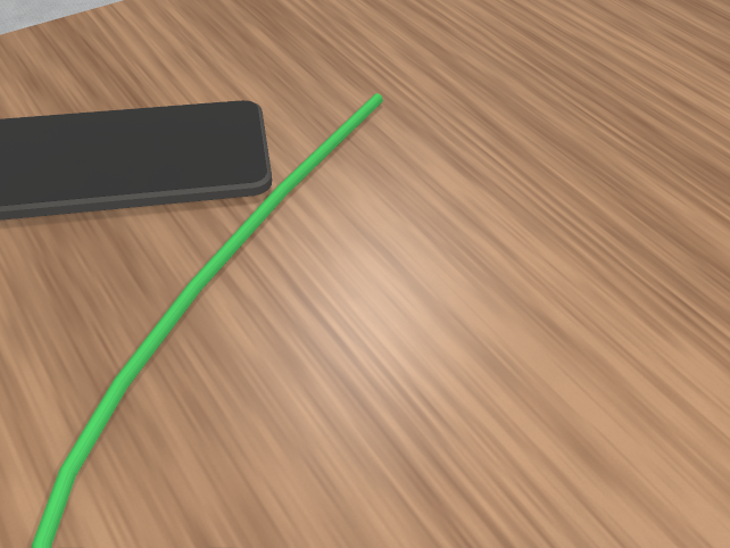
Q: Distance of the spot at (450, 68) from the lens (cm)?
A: 40
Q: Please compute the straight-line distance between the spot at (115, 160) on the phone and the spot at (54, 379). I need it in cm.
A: 12
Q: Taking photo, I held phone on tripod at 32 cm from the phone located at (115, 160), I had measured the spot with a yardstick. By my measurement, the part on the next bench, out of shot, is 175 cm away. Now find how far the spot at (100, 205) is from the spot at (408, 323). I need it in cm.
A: 15
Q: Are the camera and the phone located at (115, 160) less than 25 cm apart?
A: No.
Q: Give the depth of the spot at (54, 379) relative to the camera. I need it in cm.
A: 25
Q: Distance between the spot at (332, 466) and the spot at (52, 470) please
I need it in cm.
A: 10
